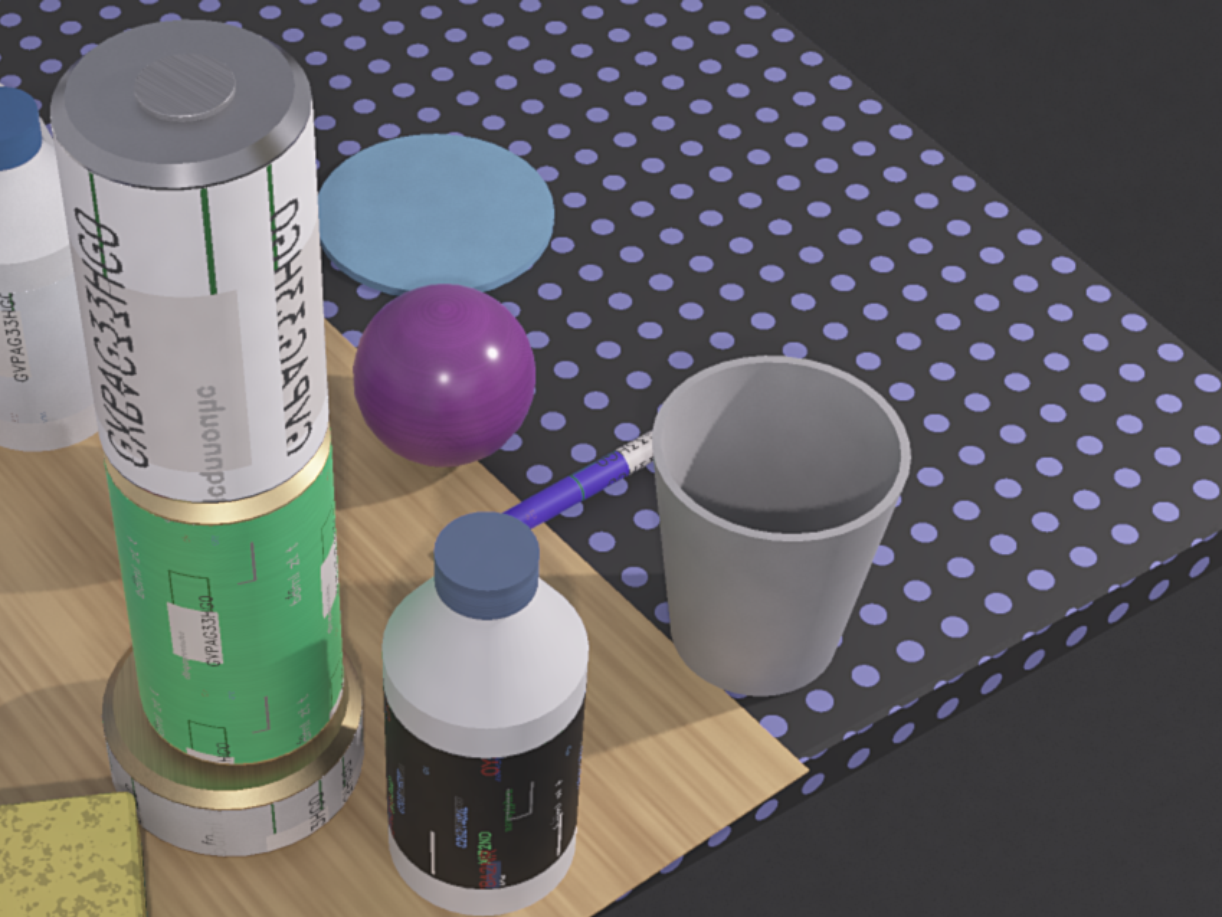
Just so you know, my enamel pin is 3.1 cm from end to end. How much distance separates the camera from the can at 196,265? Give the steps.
Real size ≈ 13.2 cm
Edge pixels: (176, 20), (202, 503)
Apparent size = √((202 − 176)² + (503 − 20)²) = 484 px
Focal length ≈ 2460 px
Distance = focal length × real size / apparent size = 2460 × 13.2 / 484 = 67.1 cm
